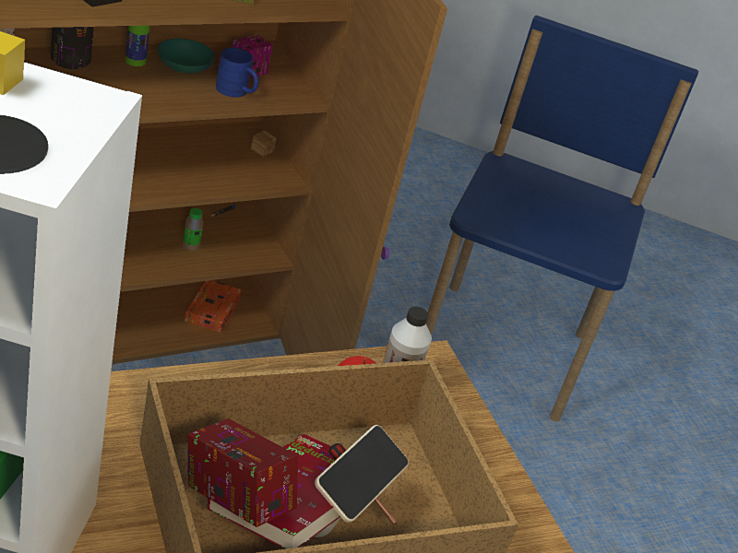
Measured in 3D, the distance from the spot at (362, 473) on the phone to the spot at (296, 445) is 0.12 m.
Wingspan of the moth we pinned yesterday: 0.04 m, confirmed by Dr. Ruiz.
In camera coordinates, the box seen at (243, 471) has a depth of 1.4 m.
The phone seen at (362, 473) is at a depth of 1.52 m.
